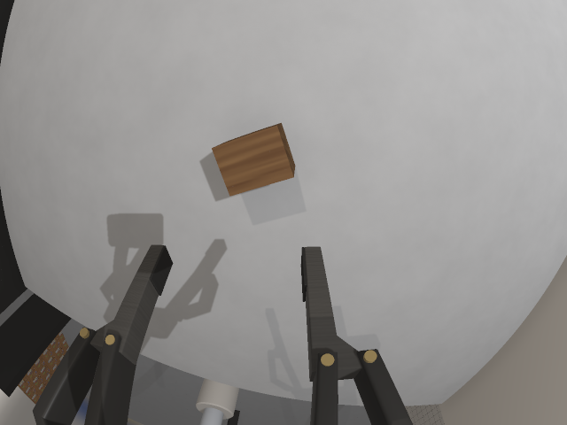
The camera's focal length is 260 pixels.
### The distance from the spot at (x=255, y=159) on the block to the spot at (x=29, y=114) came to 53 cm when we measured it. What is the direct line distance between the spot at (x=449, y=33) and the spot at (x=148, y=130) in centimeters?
~47.1 cm

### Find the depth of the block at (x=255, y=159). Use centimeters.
~29.1 cm

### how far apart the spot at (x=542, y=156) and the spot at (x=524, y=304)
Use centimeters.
~38.5 cm

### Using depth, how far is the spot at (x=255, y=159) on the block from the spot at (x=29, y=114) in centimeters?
53 cm

